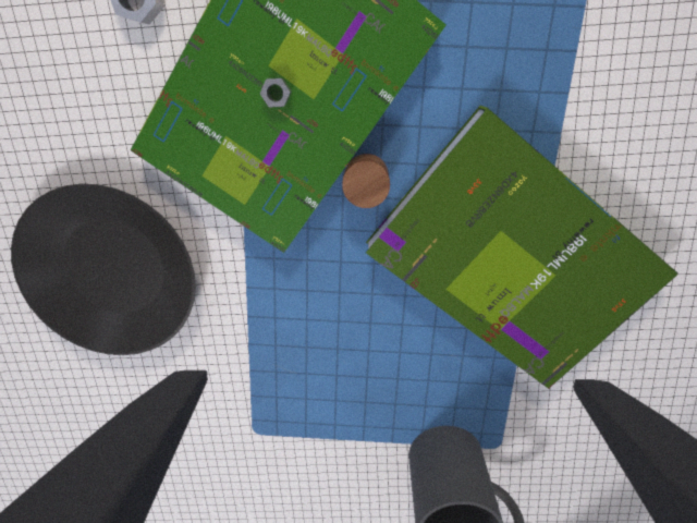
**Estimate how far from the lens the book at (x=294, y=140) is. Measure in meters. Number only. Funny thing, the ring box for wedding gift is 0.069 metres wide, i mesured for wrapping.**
0.377

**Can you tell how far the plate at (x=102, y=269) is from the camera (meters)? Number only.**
0.45

